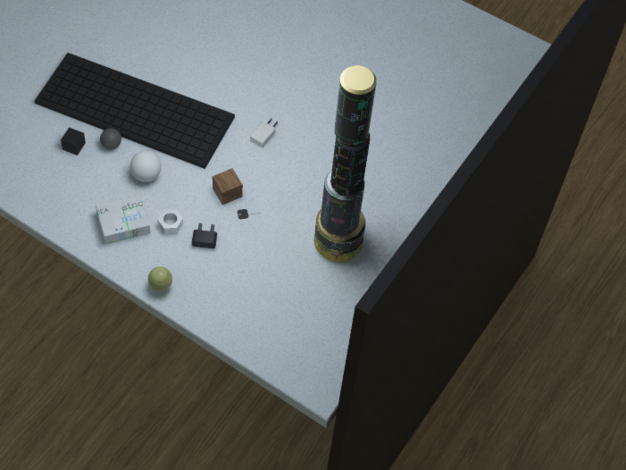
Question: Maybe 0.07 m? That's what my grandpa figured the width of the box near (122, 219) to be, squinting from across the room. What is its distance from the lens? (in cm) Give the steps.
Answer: Real size: about 8.2 cm
Edge pixels: (100, 224), (145, 213)
Size in pixels = sqrt((145 - 100)^2 + (224 - 213)^2) = 46 px
Focal length: about 1280 px
Distance = focal length * real size / size in pixels = 1280 * 8.2 / 46 = 228.2 cm
